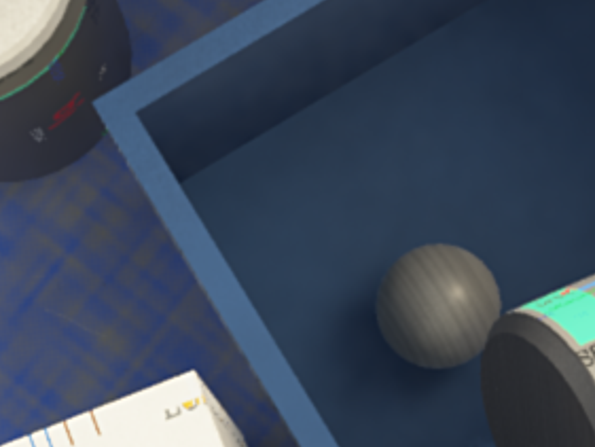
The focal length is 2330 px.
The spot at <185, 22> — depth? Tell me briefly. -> 79cm, roughly.
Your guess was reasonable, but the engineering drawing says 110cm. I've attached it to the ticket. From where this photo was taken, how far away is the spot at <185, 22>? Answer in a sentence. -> The camera is 110cm from the spot at <185, 22>.
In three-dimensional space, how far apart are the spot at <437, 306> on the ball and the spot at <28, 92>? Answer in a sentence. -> I get 20cm.
